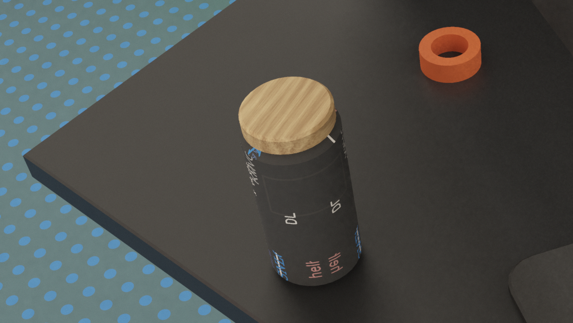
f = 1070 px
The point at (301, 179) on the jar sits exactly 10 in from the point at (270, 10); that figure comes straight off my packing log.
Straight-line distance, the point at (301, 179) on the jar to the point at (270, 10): 10 in.
